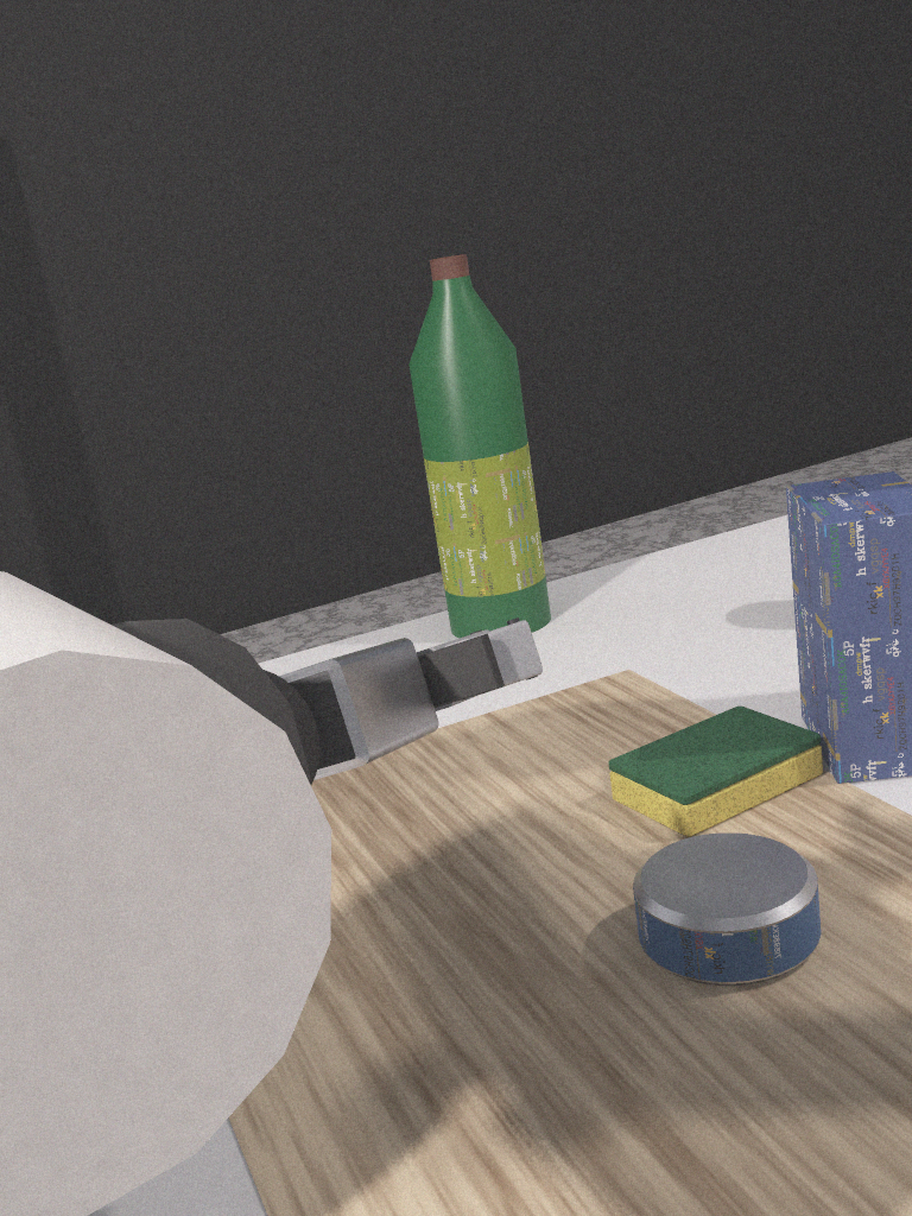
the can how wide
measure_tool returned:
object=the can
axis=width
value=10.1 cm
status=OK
10.1 cm wide.
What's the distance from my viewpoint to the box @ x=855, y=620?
The camera is 86.7 cm from the box @ x=855, y=620.
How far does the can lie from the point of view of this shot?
69.7 cm.
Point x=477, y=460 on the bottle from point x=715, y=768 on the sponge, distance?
Straight line: 47.8 cm.
